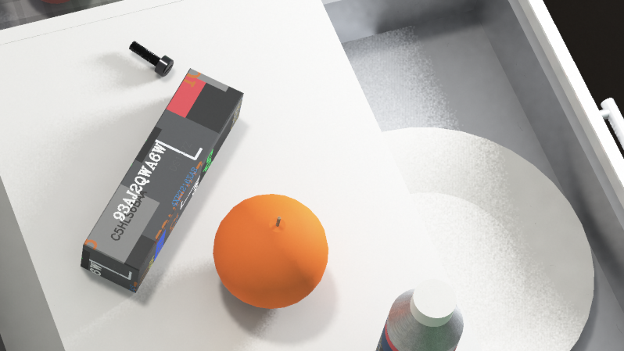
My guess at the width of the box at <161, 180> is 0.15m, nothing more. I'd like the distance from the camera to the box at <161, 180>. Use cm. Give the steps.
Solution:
Actual size ≈ 4.9 cm
Endpoints: (132, 162), (191, 196)
Size in pixels = sqrt((191 - 132)^2 + (196 - 162)^2) = 68 px
Focal length ≈ 2530 px
Distance = focal length * actual size / size in pixels = 2530 * 4.9 / 68 = 182.3 cm
